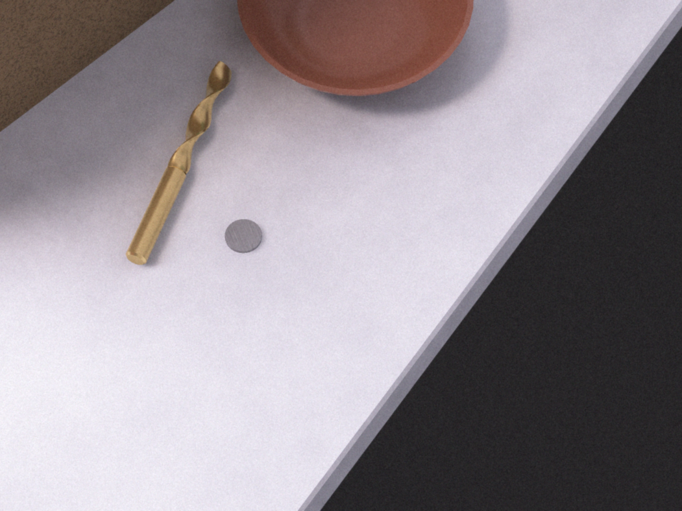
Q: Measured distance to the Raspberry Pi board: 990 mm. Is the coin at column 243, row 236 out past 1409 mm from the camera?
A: No.
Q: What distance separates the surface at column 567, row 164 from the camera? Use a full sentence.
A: The surface at column 567, row 164 is at a depth of 1223 mm.
